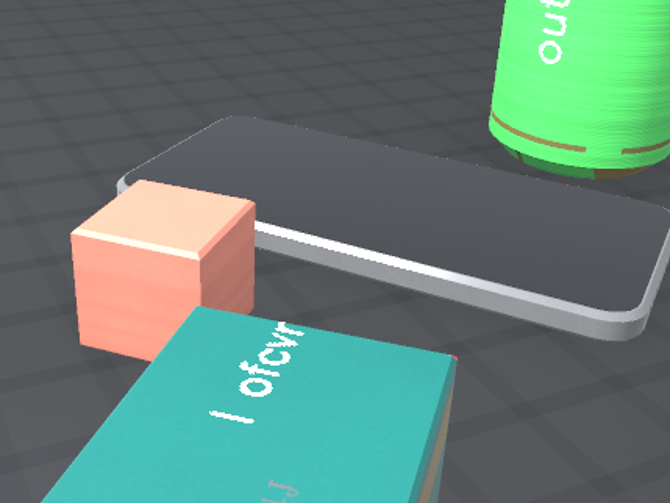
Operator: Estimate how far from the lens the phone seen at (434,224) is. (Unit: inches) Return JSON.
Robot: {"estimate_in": 10.2}
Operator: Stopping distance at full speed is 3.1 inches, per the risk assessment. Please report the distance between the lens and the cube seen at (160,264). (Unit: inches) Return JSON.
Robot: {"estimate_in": 7.7}
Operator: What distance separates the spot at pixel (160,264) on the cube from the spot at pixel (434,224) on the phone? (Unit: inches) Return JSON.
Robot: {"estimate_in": 3.5}
